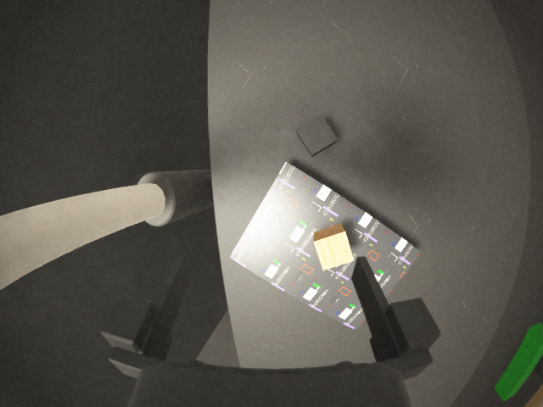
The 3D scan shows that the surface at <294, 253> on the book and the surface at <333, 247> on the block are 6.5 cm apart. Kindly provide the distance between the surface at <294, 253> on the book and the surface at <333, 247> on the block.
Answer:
6.5 cm
